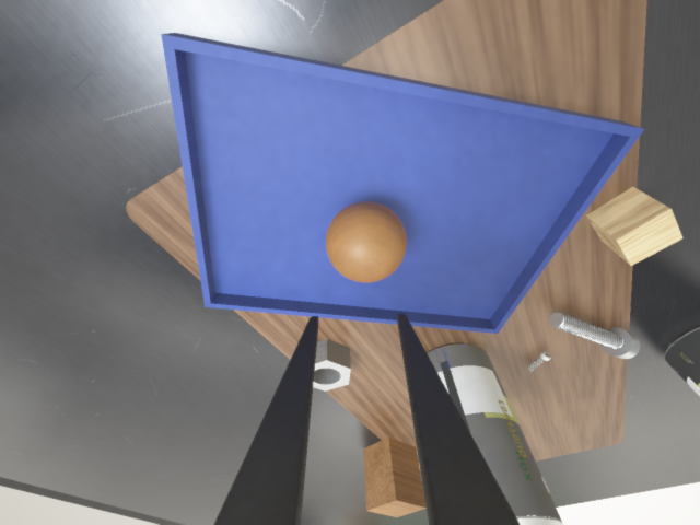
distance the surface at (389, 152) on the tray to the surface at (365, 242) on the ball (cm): 5
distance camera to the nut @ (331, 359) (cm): 24.2
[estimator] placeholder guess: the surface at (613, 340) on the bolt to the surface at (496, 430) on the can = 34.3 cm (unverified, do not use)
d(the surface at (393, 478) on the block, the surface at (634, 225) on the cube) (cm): 32.4
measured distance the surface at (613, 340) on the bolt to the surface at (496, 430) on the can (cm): 12.5
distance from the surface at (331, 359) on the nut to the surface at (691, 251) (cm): 26
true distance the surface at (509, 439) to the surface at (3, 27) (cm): 32.8
